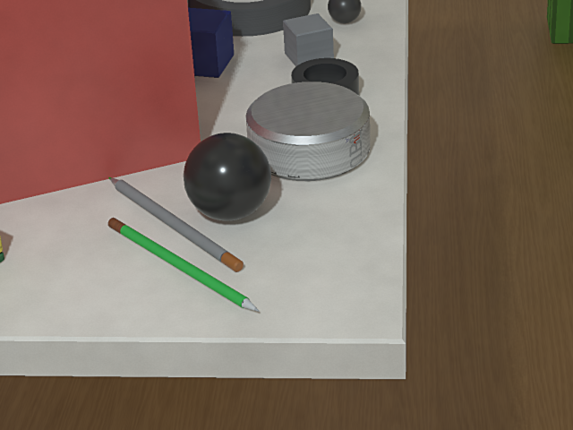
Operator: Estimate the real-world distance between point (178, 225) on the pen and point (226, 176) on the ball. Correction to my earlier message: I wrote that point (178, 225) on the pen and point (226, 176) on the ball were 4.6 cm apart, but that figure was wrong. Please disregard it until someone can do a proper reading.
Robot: 4.9 cm
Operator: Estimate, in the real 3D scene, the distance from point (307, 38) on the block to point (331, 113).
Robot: 13.7 cm
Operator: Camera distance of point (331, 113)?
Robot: 96.9 cm
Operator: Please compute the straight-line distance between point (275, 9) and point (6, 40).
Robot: 30.3 cm
